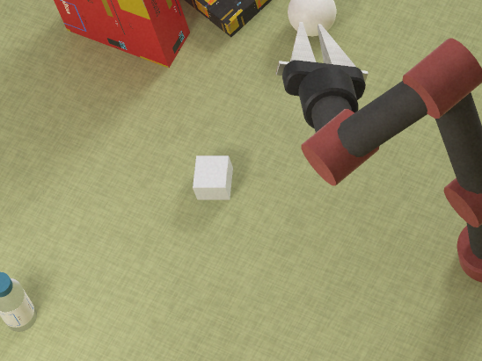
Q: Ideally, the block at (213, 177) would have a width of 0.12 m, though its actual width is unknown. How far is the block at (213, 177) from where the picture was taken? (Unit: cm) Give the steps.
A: Actual span ~ 5.1 cm
Edge pixels: (193, 177), (231, 177)
Apparent span = 231 - 193 = 38 px
Focal length ~ 2020 px
Depth = focal length * actual span / apparent span = 2020 * 5.1 / 38 = 271.1 cm
